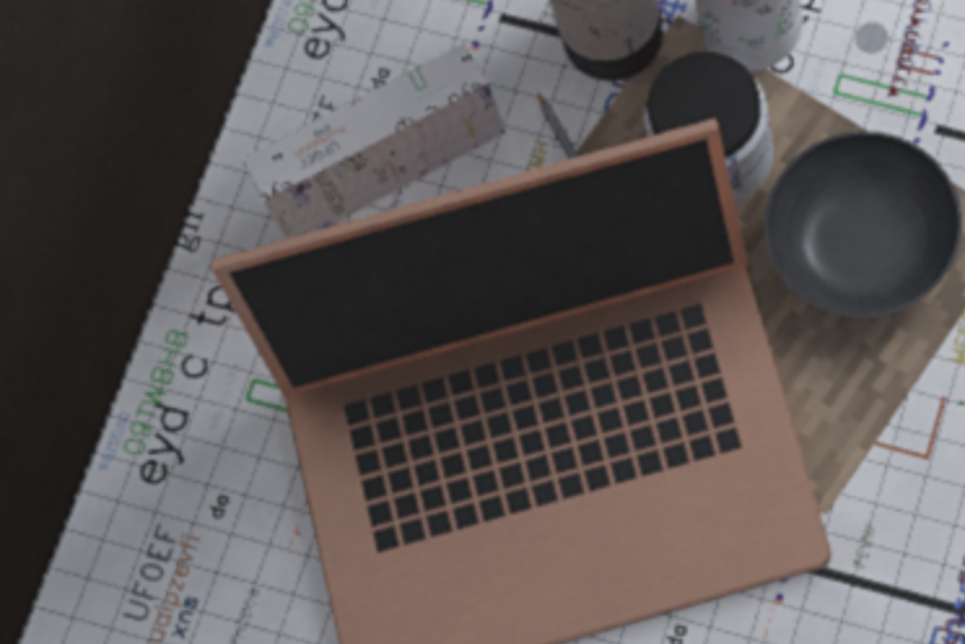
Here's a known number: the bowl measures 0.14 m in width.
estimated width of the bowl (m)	0.14
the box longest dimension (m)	0.17
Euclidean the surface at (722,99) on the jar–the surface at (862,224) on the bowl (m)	0.15
